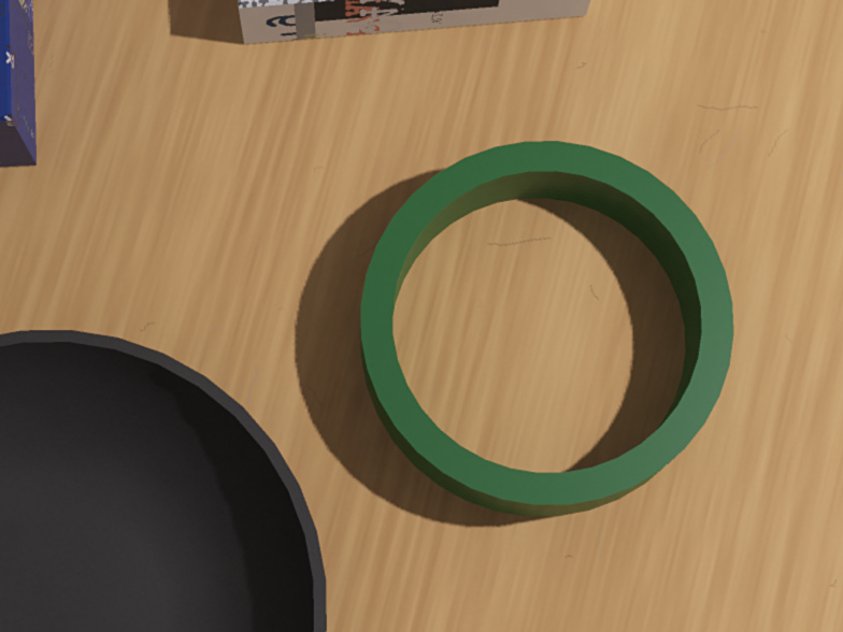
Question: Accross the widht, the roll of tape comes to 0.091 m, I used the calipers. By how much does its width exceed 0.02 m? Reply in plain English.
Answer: That would be 0.071 m.

